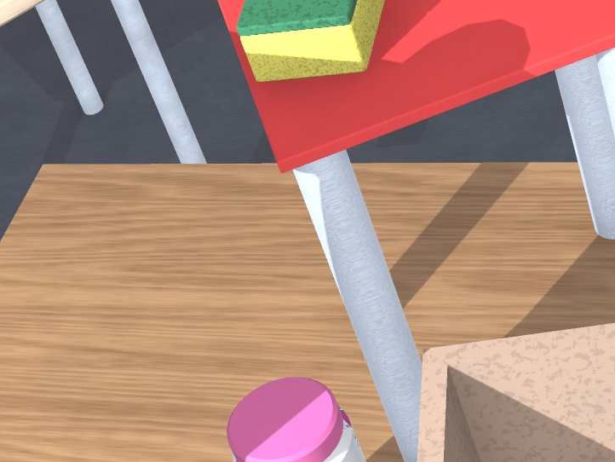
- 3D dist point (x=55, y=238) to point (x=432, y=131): 1.13 metres
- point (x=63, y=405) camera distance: 1.275 metres
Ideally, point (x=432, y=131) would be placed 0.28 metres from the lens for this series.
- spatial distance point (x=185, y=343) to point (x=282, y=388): 0.279 metres
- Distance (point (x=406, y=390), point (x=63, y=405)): 0.273 metres
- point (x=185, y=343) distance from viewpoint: 1.285 metres
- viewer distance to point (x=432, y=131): 2.474 metres
